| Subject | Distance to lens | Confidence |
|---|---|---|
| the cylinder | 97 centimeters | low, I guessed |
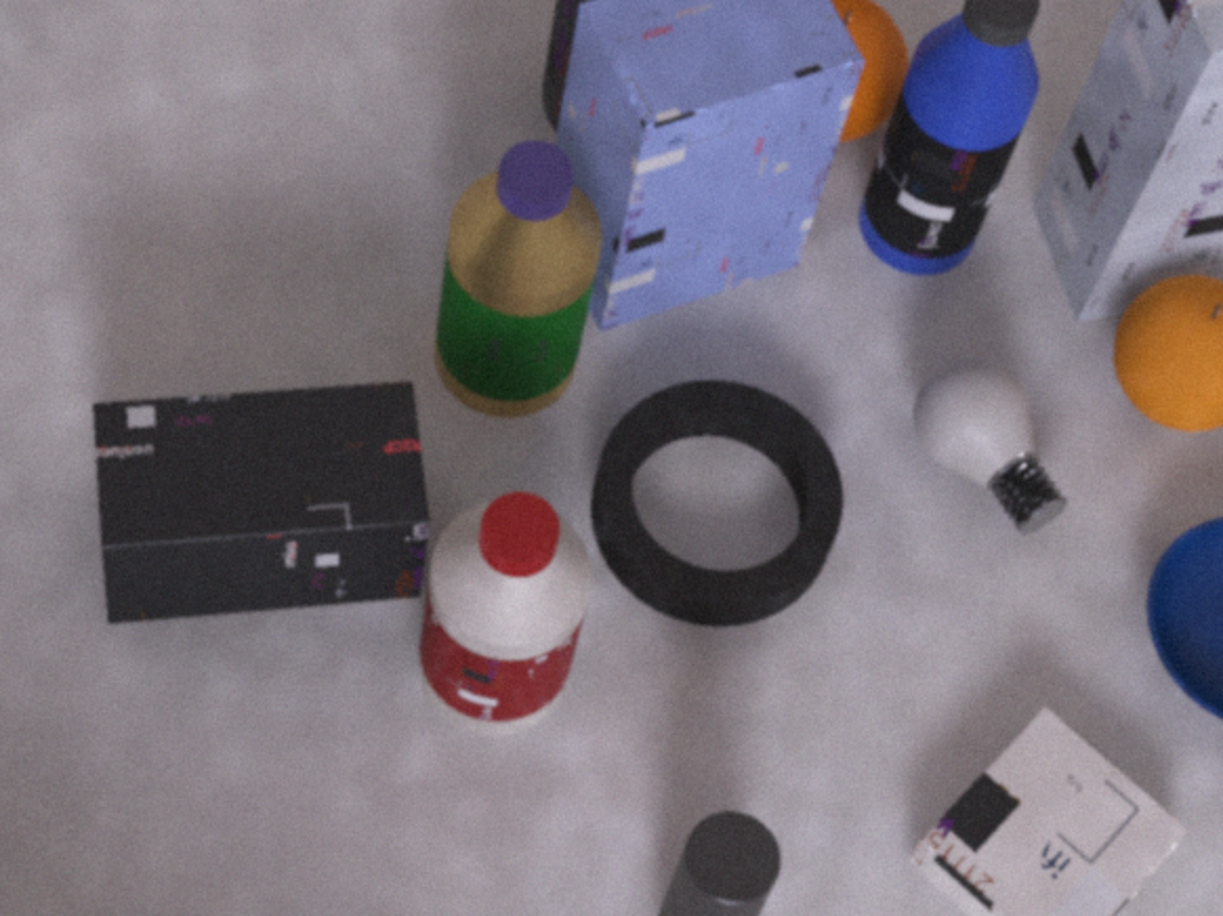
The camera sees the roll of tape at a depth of 126 centimeters.
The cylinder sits 108 centimeters from the camera.
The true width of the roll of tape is 10 centimeters.
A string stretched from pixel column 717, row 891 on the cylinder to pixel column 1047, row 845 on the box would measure 16 centimeters.
